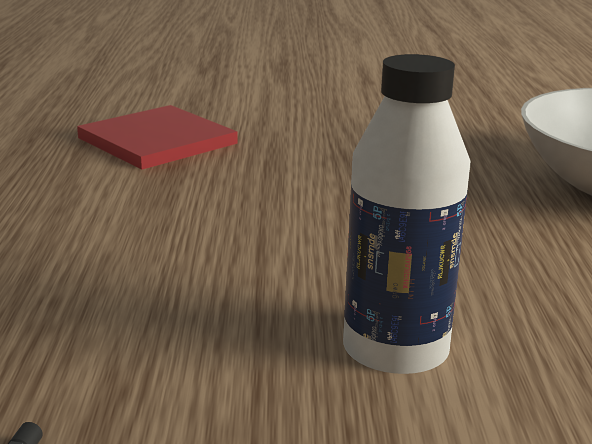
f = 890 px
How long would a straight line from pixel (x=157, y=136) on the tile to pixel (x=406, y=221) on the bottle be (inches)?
13.2 inches

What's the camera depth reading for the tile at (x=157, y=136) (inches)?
26.3 inches

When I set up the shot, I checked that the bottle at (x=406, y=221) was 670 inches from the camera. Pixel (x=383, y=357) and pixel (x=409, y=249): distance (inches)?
2.2 inches

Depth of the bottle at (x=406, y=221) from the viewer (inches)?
That 670 inches doesn't fit this picture. I'd estimate 14.8 inches.

